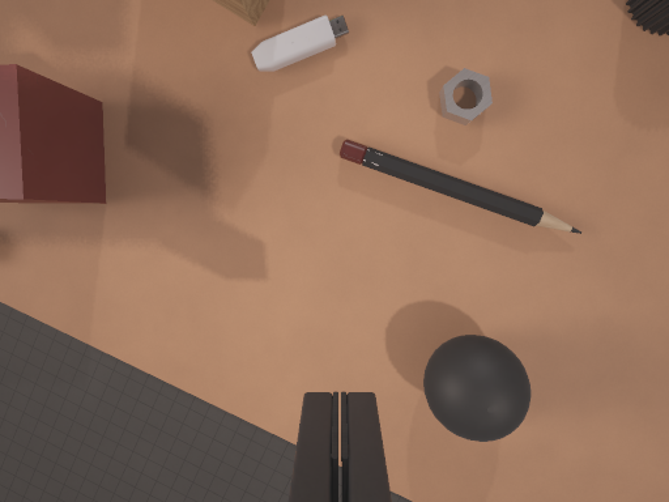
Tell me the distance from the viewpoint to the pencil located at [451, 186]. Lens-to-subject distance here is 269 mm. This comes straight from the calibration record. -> 269 mm
